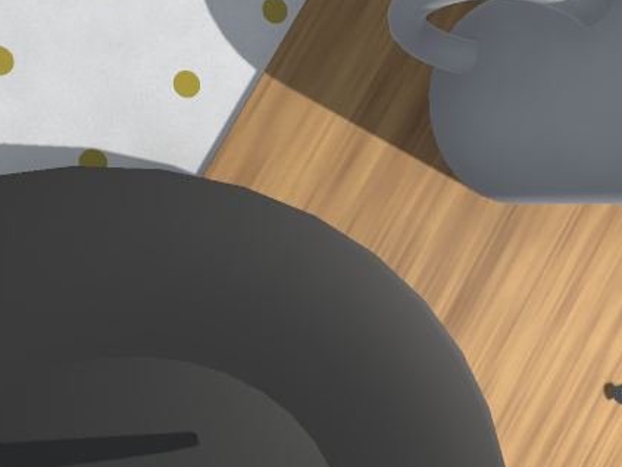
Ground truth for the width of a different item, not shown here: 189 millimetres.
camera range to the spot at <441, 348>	183 millimetres
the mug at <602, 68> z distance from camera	127 millimetres
